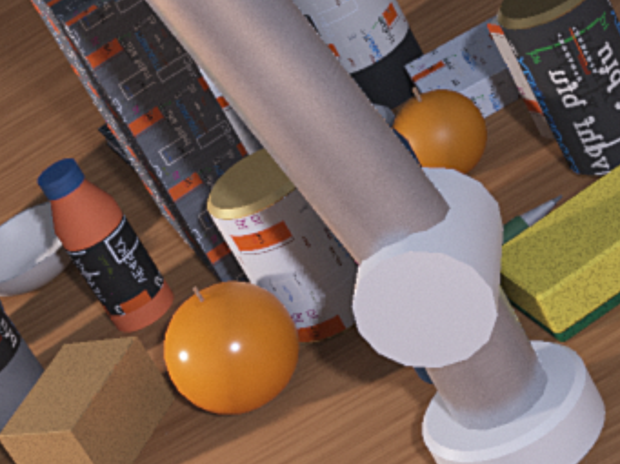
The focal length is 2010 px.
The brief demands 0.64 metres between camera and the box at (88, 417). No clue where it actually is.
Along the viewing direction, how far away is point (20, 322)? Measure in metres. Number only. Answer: 1.49
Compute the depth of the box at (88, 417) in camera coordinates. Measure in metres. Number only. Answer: 1.23
